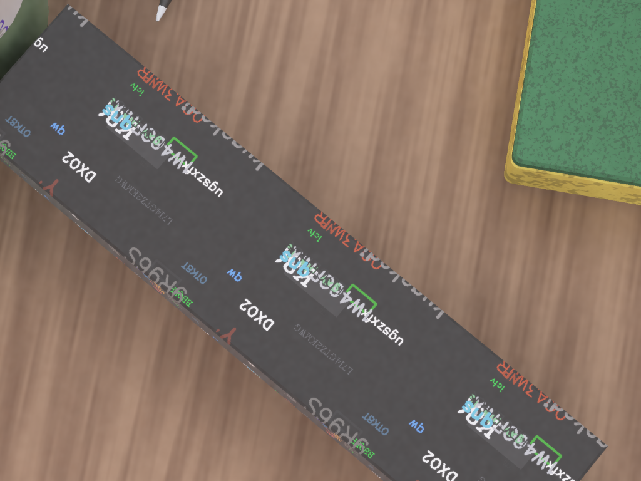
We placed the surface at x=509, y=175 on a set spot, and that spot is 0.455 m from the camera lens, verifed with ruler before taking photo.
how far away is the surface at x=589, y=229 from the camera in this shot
around 0.461 m
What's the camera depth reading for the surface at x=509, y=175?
0.455 m
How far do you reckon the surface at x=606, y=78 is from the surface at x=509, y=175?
around 0.035 m
